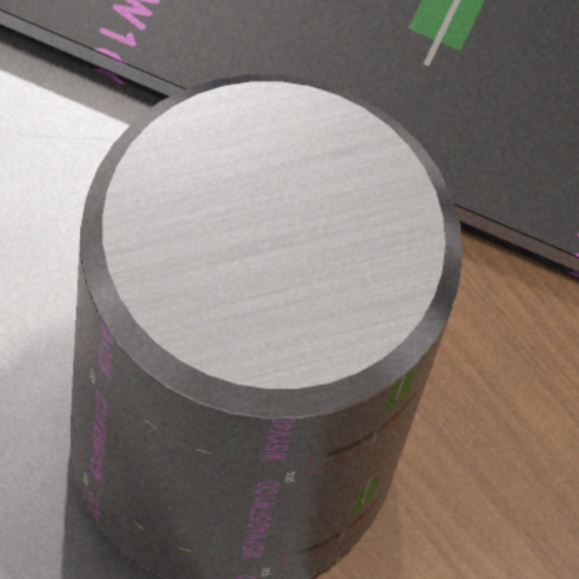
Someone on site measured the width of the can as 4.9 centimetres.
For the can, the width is 4.9 centimetres.
